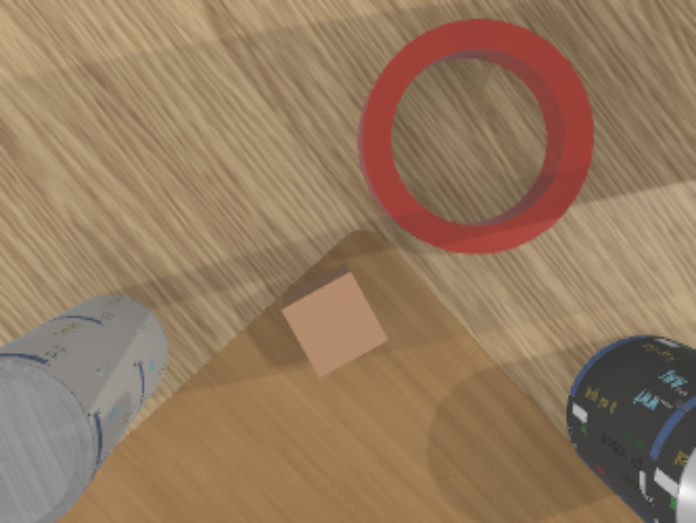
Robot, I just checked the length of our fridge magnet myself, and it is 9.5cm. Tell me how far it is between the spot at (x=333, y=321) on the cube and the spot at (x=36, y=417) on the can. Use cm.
13.5

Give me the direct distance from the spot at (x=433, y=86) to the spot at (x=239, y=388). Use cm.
16.8

